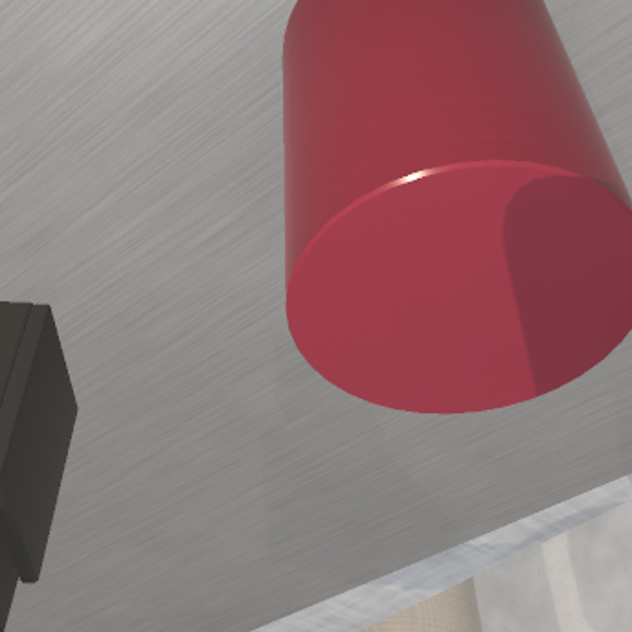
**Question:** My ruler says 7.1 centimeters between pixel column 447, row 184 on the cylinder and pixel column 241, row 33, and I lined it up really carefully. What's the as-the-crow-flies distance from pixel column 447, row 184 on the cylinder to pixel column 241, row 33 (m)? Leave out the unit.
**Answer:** 0.071

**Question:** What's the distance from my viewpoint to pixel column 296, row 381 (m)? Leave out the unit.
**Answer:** 0.235

